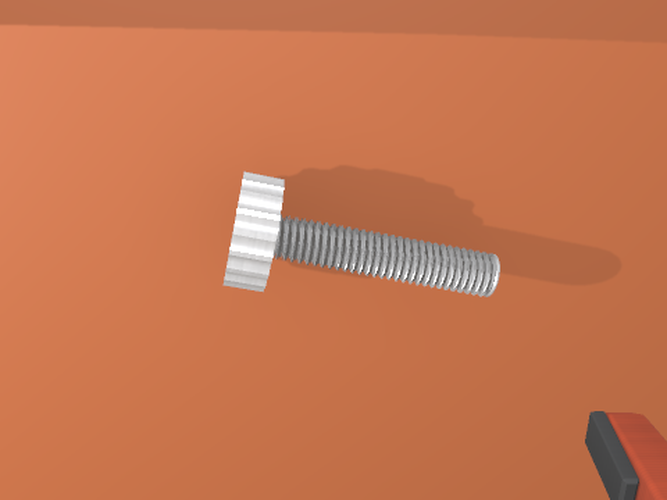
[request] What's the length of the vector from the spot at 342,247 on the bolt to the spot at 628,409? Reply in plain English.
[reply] They're about 151 mm apart.
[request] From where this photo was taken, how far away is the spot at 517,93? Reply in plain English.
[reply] I'd estimate 246 mm.
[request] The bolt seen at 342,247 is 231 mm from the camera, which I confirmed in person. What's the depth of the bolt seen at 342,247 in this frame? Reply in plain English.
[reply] The depth is 231 mm.
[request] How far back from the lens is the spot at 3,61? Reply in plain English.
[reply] The depth is 229 mm.
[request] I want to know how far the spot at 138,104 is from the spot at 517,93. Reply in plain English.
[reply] Straight line: 132 mm.
